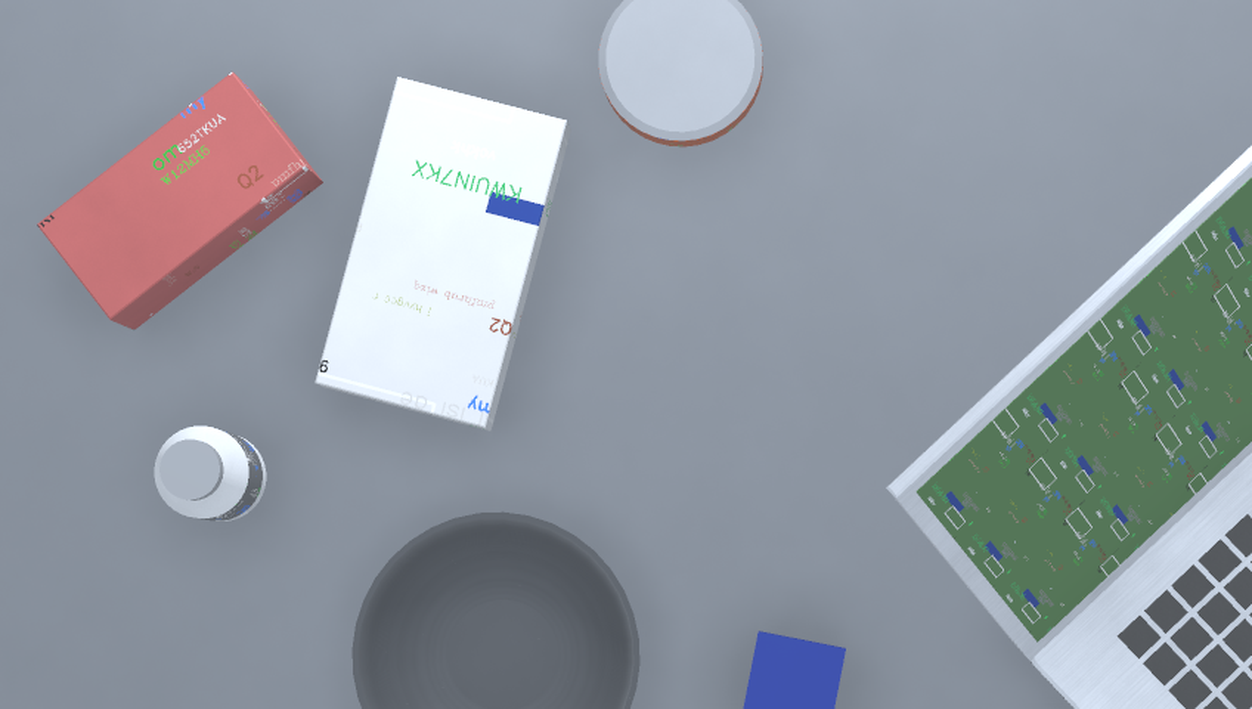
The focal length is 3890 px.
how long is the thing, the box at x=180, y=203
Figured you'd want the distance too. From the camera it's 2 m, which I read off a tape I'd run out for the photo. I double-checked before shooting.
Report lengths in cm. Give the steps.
Depth = 200.0 cm (as stated)
Endpoints: (80, 281), (279, 126)
Size in the image = √((279 − 80)² + (281 − 126)²) = 252 px
Actual size = depth × size in the image / focal length = 200.0 × 252 / 3890 = 13.0 cm
